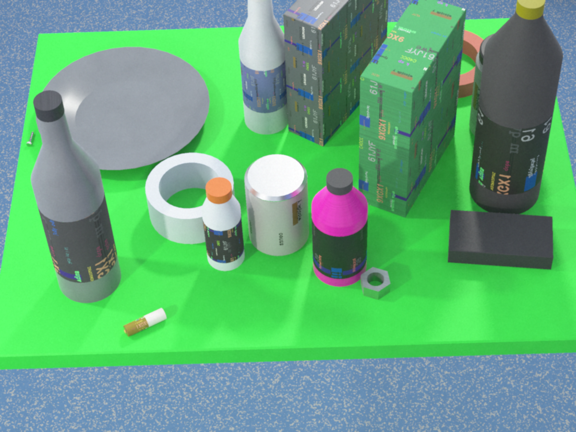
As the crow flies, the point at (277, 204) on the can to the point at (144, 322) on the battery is 0.2 m.
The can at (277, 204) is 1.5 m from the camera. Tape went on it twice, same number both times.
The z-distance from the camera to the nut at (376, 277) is 1.5 m.
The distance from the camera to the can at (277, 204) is 1.5 m.
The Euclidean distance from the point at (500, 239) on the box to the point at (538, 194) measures 0.1 m.
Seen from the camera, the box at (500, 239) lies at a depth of 1.6 m.
